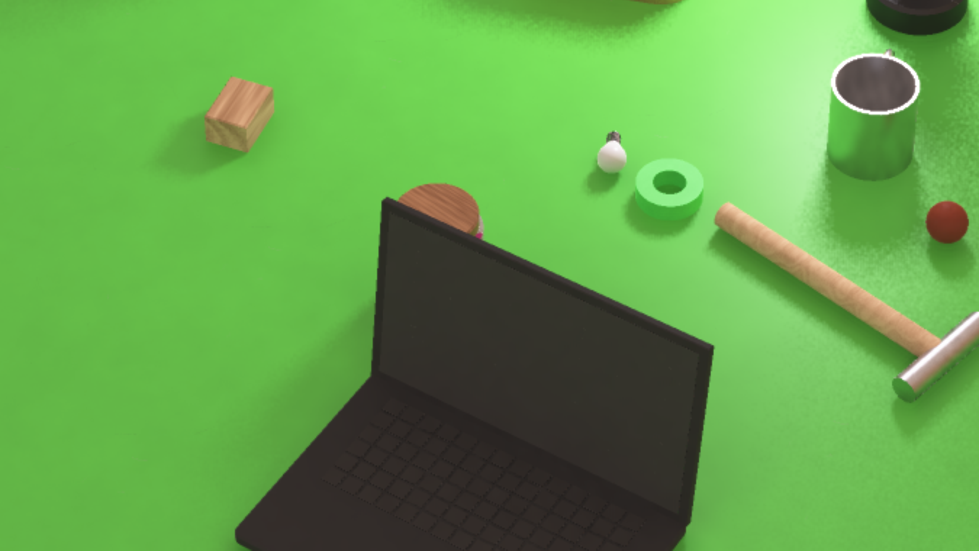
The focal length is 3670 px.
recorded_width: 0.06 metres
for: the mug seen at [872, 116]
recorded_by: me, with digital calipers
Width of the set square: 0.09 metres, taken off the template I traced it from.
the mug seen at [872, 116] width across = 0.06 metres
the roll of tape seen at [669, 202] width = 0.05 metres
